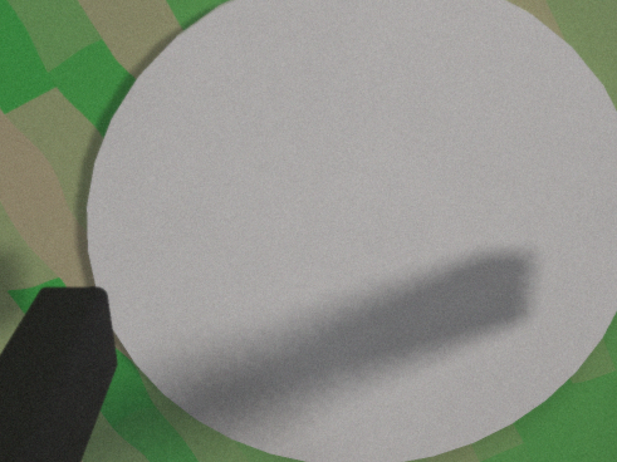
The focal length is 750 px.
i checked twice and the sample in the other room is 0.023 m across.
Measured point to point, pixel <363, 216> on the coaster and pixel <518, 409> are 0.051 m apart.
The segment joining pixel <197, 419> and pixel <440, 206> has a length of 0.063 m.
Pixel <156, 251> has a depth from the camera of 0.129 m.
